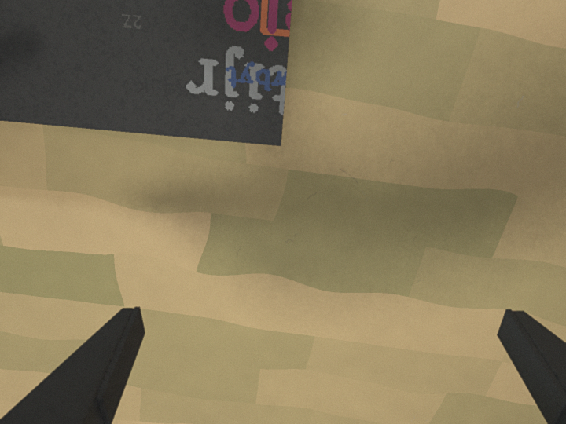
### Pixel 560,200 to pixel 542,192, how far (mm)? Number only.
9

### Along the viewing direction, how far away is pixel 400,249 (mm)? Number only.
192

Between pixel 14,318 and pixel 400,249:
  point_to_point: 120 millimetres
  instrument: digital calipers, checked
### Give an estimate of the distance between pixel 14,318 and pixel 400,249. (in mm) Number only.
120

